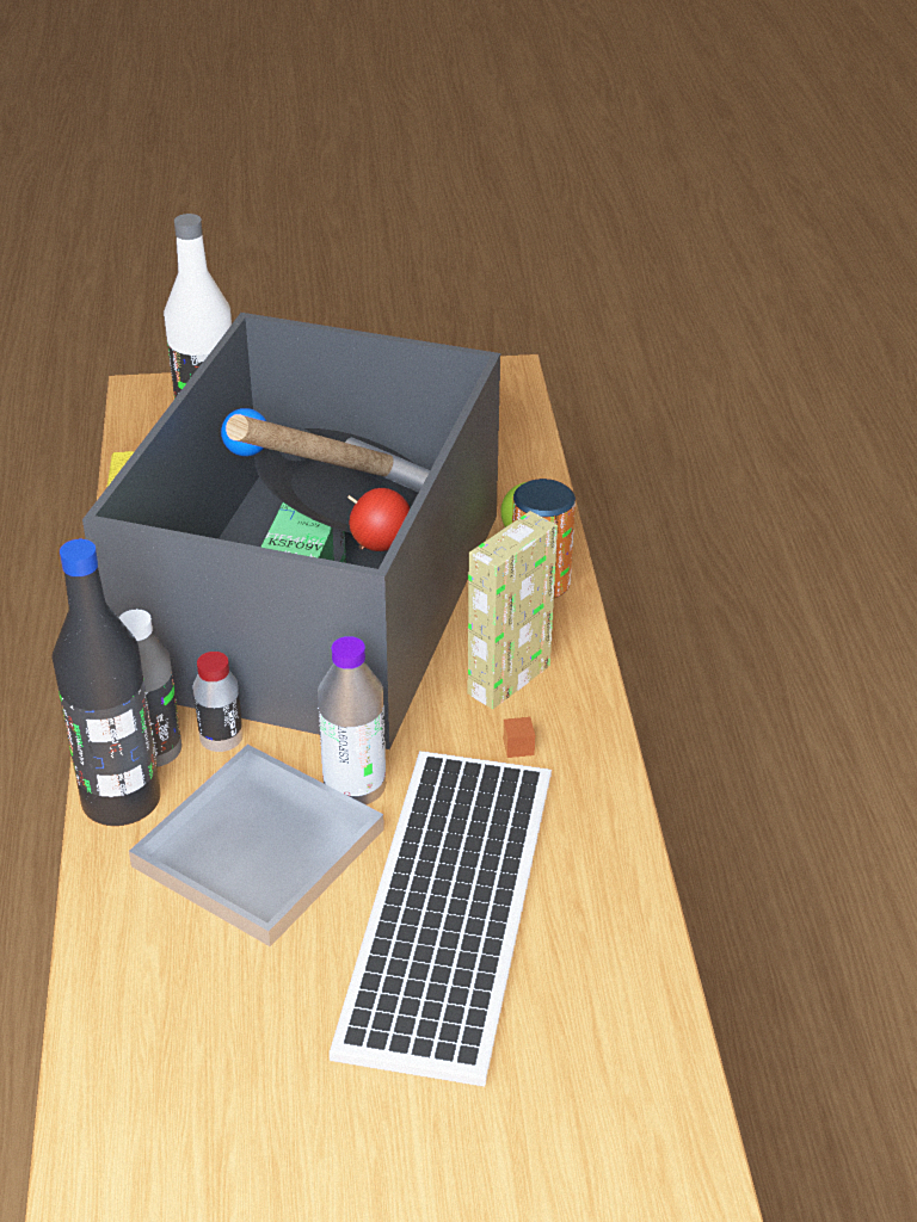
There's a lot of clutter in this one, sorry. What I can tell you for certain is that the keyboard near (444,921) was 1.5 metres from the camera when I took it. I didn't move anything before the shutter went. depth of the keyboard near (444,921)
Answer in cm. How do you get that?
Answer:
Distance = 150.0 cm (given)
There's nothing to calculate: the depth is 150.0 cm.
